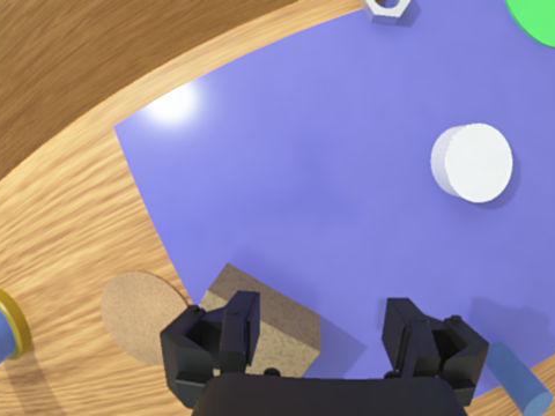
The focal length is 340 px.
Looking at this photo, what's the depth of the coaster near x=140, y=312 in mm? The depth is 282 mm.
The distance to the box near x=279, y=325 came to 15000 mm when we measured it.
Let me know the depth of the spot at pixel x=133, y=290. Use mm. Close to 279 mm.
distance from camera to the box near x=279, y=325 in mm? That 15000 mm doesn't fit this picture. I'd estimate 219 mm.
